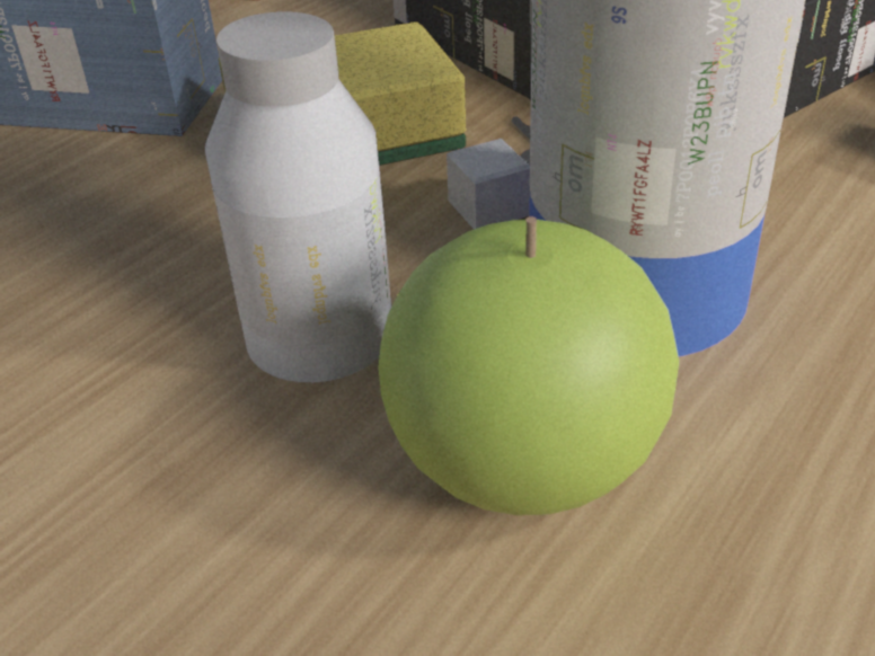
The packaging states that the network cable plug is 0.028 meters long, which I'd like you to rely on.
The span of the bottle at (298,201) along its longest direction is 0.109 meters.
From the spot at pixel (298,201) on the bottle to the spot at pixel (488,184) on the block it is 0.105 meters.
